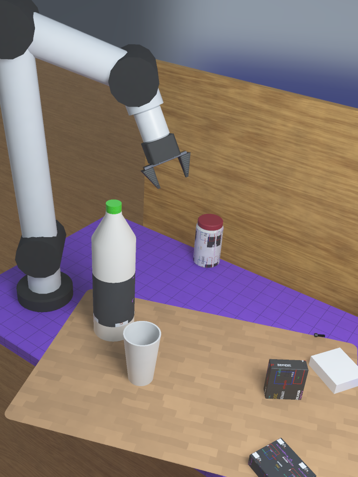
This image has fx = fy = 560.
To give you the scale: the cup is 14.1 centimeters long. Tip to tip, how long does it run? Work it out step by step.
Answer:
Physical span: about 14.1 cm (your figure)
There's nothing to calculate: the length is 14.1 cm.
